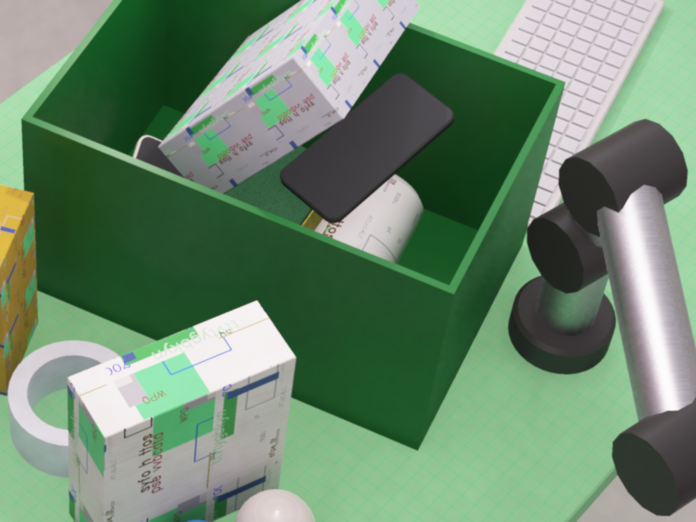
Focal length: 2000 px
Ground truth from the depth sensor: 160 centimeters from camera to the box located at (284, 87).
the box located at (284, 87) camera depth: 160 centimeters
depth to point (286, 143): 163 centimeters
